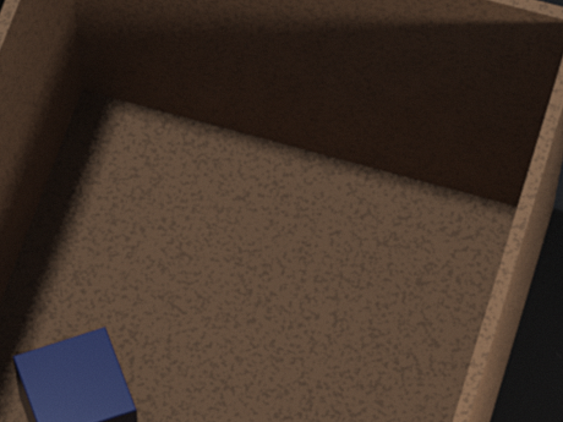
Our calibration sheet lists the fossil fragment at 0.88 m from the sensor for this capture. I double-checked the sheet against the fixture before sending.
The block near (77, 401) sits 1.7 m from the camera.
